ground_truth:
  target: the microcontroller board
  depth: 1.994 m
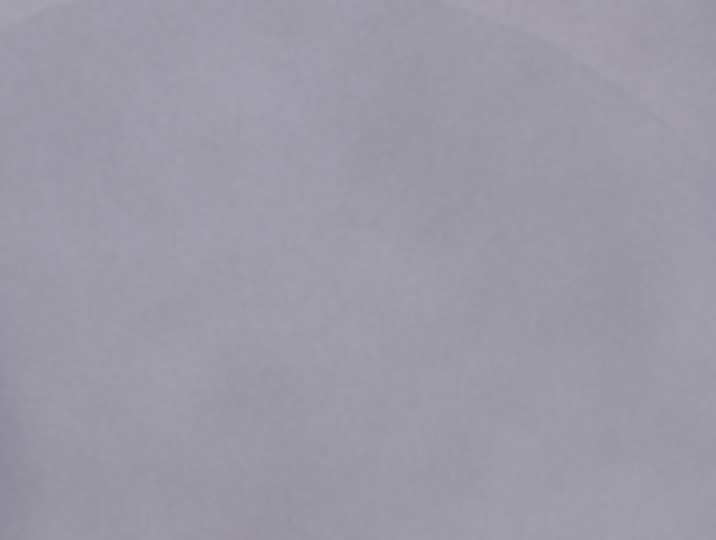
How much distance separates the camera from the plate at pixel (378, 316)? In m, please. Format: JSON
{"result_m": 0.106}
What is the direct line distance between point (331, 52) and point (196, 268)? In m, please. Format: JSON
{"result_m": 0.026}
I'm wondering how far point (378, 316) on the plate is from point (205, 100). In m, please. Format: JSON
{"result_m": 0.029}
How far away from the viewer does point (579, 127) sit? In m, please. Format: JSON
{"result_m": 0.103}
